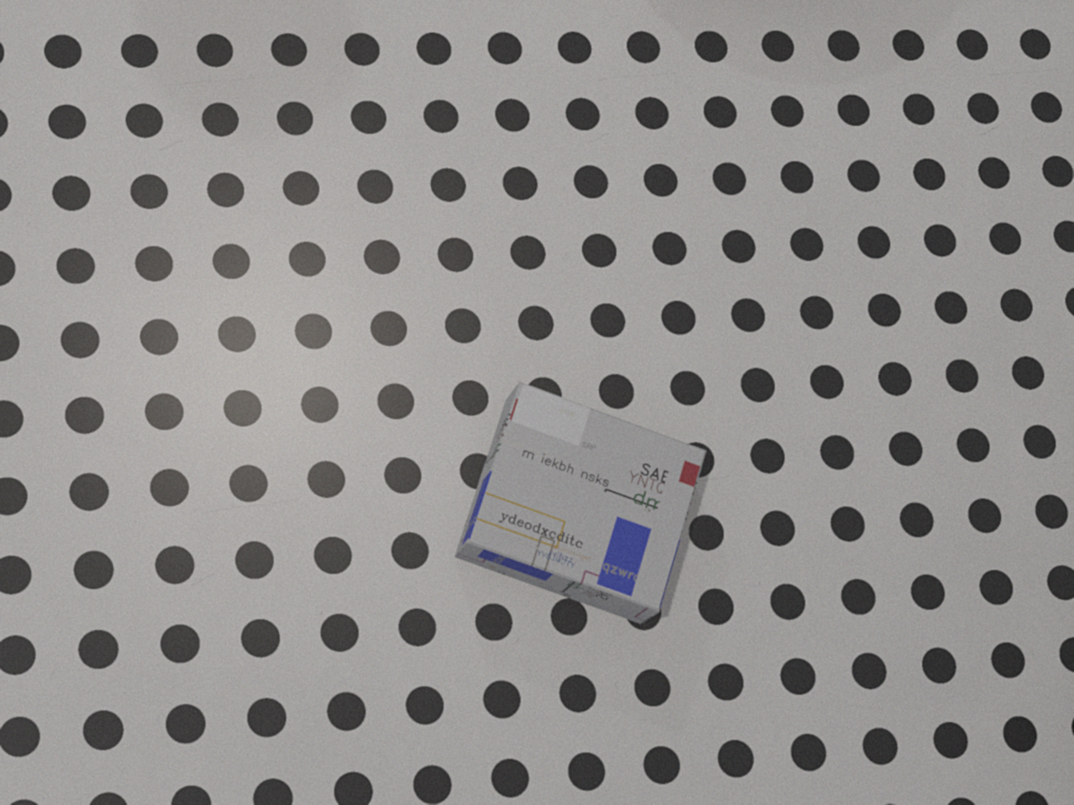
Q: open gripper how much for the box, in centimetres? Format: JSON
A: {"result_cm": 8.5}
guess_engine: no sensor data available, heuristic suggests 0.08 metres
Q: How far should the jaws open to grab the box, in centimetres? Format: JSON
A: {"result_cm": 8.5}
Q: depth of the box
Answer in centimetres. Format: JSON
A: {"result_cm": 93.2}
